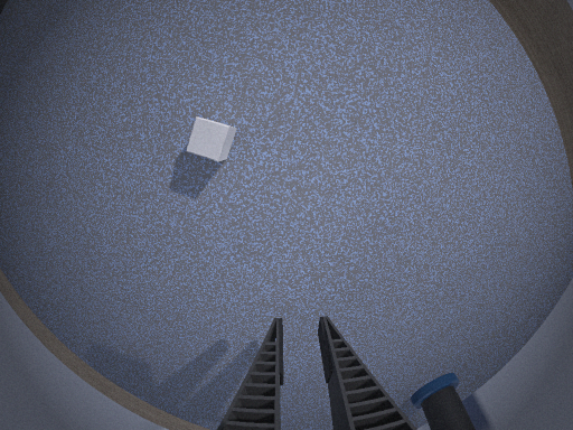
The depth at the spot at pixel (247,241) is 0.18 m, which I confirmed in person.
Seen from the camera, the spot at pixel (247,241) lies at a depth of 0.18 m.
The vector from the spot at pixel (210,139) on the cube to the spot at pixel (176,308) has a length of 0.18 m.
